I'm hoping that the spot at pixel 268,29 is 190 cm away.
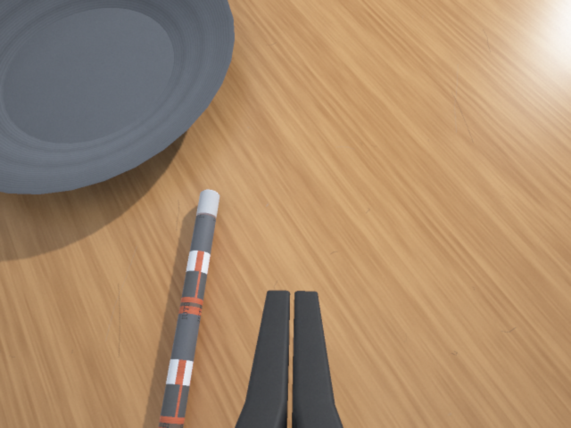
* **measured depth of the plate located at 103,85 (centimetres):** 27
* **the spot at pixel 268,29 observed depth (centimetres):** 29
